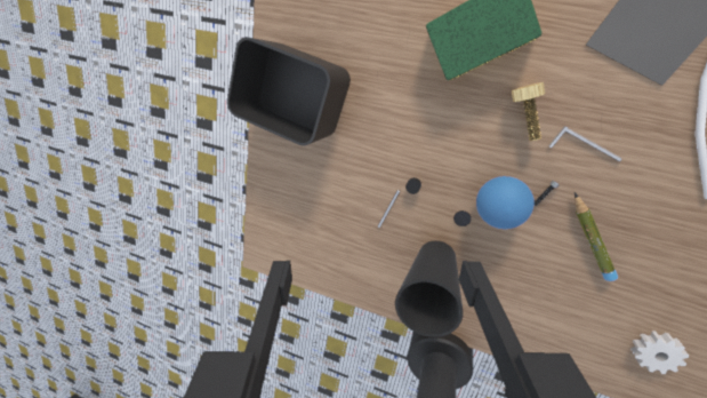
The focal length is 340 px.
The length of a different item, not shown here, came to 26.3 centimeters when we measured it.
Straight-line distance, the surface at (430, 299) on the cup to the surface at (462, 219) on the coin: 10.3 centimeters.
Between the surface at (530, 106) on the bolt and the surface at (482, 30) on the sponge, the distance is 8.9 centimeters.
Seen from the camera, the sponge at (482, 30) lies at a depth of 31.1 centimeters.
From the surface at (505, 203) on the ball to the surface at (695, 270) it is 21.8 centimeters.
